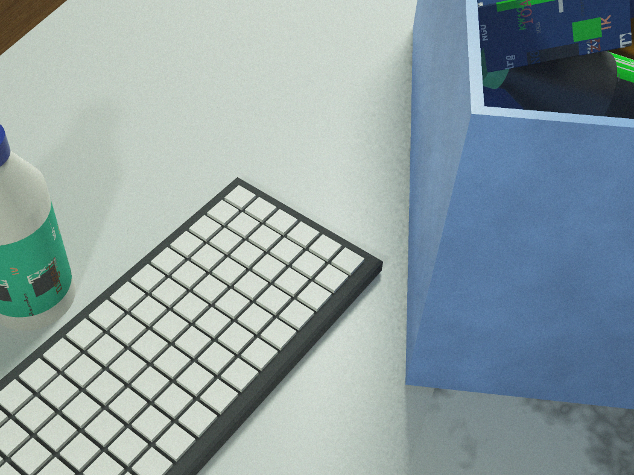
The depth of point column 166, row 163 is 0.64m.
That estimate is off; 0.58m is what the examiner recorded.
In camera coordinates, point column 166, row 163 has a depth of 0.58m.
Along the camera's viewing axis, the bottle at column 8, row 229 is 0.42m out.
